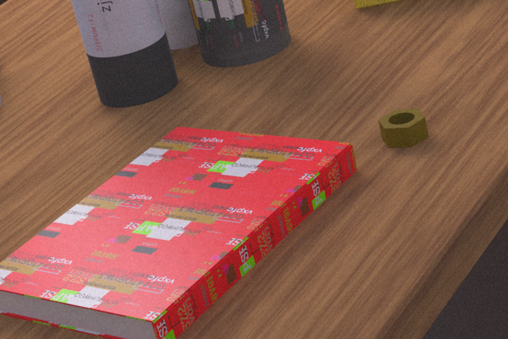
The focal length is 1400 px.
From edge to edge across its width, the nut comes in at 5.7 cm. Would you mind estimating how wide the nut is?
5.7 cm
